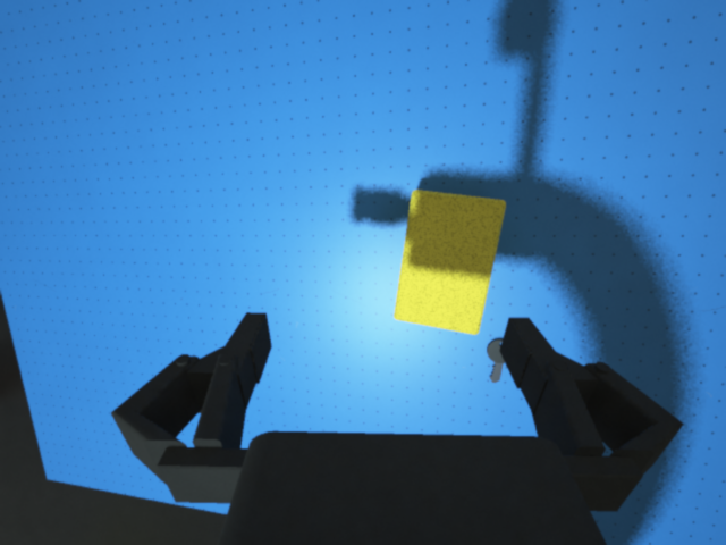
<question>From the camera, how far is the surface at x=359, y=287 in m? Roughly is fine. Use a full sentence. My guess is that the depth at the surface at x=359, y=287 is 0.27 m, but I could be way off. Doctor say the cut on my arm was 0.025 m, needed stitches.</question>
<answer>Measured from the camera, the surface at x=359, y=287 is 0.31 m away.</answer>
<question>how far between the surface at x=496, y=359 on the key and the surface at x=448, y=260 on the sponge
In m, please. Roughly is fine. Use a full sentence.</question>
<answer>From the surface at x=496, y=359 on the key to the surface at x=448, y=260 on the sponge it is 0.1 m.</answer>
